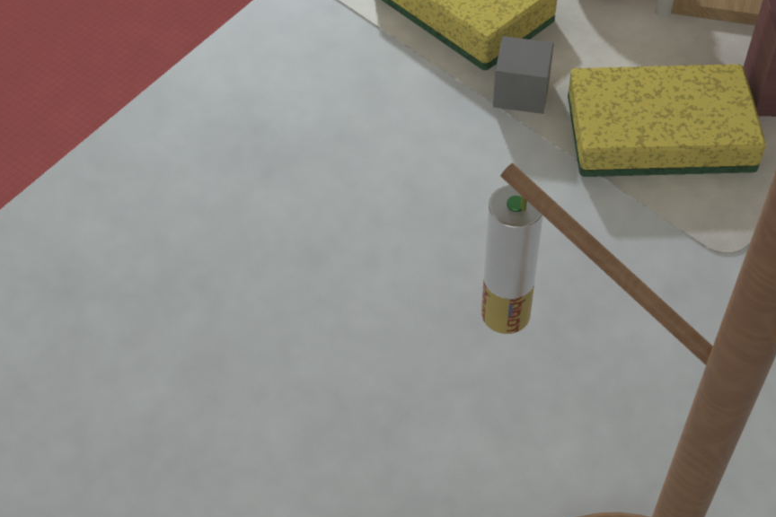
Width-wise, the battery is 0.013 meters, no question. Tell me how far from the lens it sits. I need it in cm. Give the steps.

Real span ≈ 1.3 cm, as given
Edges: (485, 258), (536, 261)
Span in pixels = √((536 − 485)² + (261 − 258)²) = 51 px
Focal length ≈ 1170 px
Depth = focal length × real span / span in pixels = 1170 × 1.3 / 51 = 29.8 cm
